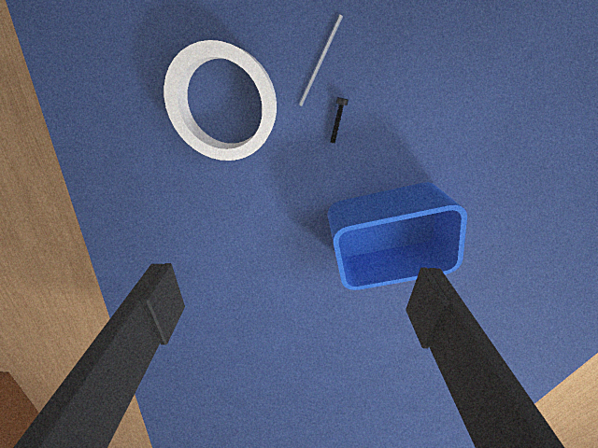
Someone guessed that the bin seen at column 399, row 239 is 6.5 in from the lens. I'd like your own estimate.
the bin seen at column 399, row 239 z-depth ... 13 in
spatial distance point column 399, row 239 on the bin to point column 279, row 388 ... 15.9 in
